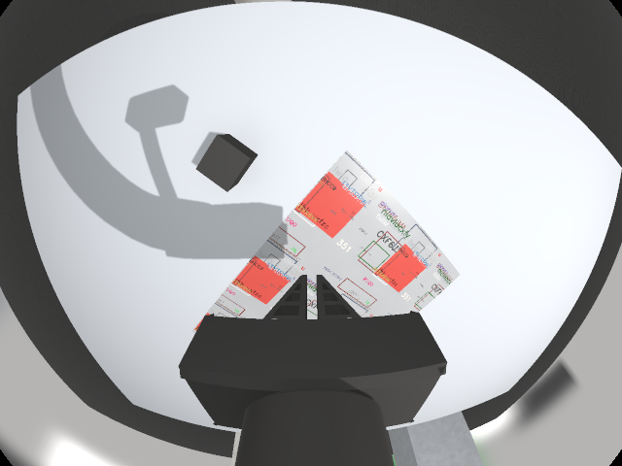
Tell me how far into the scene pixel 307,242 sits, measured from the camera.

22.9 cm

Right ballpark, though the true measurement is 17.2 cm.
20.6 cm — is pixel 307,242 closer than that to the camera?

yes

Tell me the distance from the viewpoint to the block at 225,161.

12.3 cm

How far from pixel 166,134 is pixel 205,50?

6.5 cm

